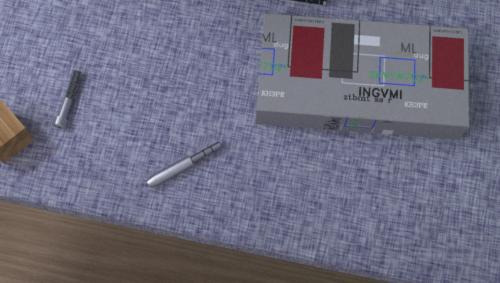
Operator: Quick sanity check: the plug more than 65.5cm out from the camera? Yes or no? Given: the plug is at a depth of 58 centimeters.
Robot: No.
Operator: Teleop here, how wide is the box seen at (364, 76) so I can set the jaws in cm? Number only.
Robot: 8.2
